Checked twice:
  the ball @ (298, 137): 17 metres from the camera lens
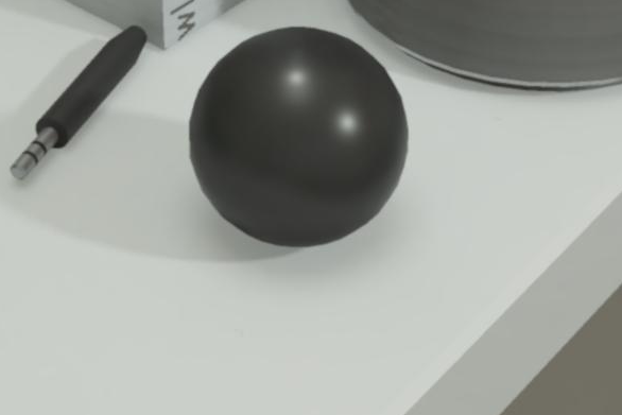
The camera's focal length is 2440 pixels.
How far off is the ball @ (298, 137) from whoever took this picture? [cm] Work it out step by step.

17 metres can't be right, so I'll go by the picture.
Physical size ≈ 3.9 cm
Edges: (189, 136), (408, 136)
Size in pixels = 408 - 189 = 219 px
Distance = focal length × physical size / size in pixels = 2440 × 3.9 / 219 = 43.5 cm
